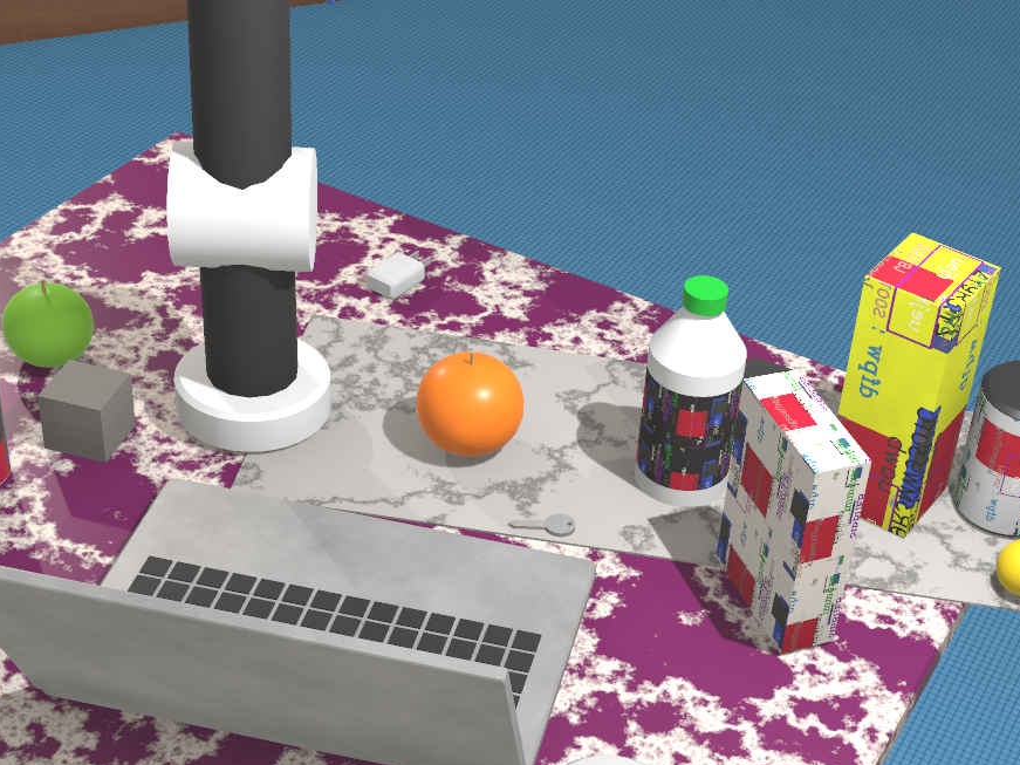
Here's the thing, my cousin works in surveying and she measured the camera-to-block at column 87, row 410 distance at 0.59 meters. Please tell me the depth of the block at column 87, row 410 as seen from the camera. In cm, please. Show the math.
Depth ≈ 59.0 cm (your figure)
Answer: 59.0 cm
